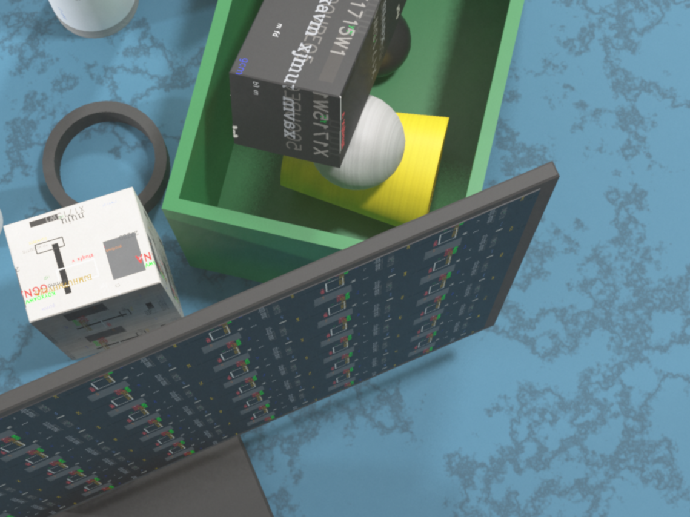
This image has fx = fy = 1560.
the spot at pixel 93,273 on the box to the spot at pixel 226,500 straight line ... 21.3 cm
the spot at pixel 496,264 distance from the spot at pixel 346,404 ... 32.4 cm
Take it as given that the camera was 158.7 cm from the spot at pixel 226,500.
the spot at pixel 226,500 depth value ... 158.7 cm
